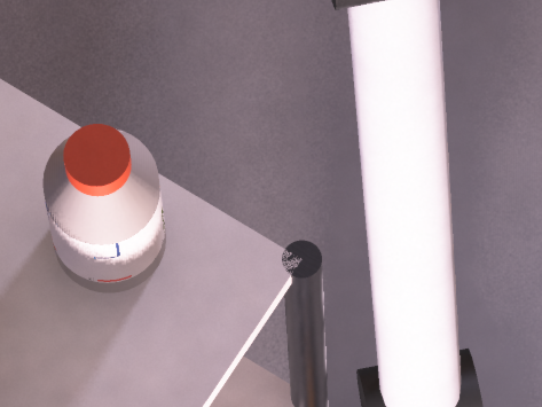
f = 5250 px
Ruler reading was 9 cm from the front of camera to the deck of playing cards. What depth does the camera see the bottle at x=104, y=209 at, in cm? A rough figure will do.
roughly 237 cm
